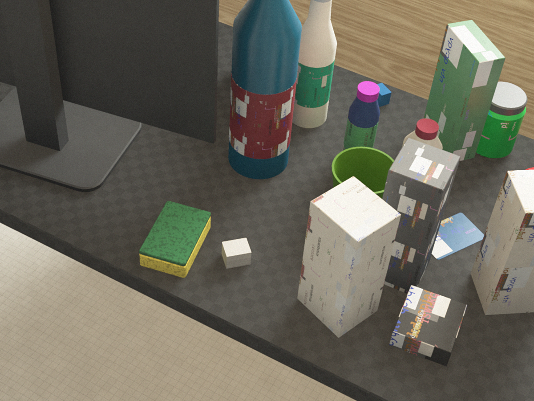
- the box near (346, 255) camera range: 964 mm
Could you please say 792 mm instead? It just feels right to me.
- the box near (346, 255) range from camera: 964 mm
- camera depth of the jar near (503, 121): 1249 mm
